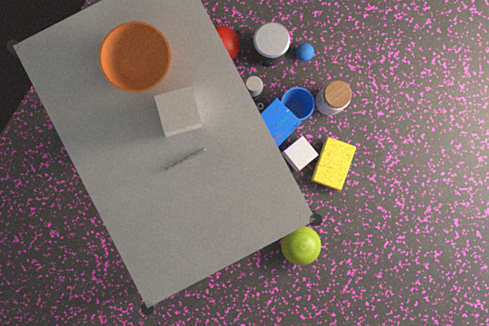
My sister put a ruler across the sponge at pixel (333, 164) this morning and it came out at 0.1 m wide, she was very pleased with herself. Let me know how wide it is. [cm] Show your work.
True size ~ 10.0 cm (your figure)
No estimate is needed, so the answer is 10.0 cm.
